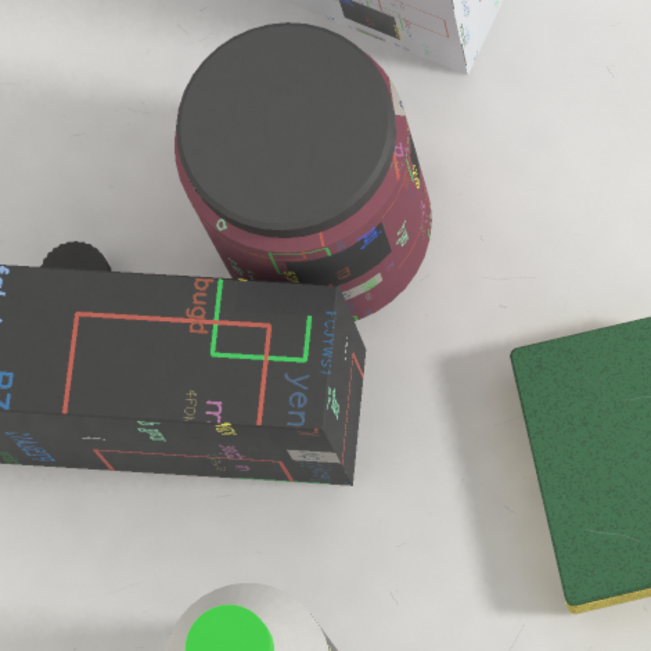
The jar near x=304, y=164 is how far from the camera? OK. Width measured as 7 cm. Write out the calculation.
Real size ≈ 7.0 cm, as given
Edge pixels: (202, 225), (406, 123)
Apparent size = √((406 - 202)² + (225 - 123)²) = 228 px
Focal length ≈ 3120 px
Distance from the camera = focal length × real size / apparent size = 3120 × 7.0 / 228 = 95.8 cm
